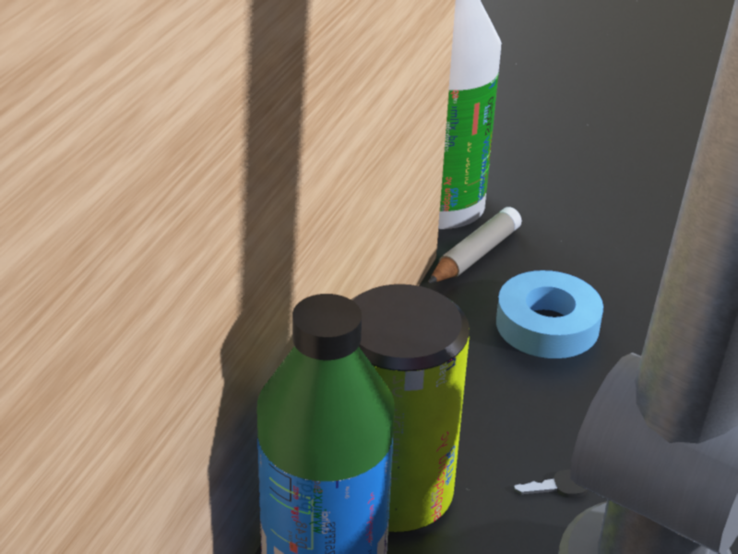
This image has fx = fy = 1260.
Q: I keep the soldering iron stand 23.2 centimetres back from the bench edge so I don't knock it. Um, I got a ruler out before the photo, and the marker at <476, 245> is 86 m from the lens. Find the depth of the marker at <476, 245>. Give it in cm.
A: Roughly 86 centimetres. The 86 m figure must have the wrong number or unit.
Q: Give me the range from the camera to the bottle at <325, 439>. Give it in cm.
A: 54.9 centimetres.
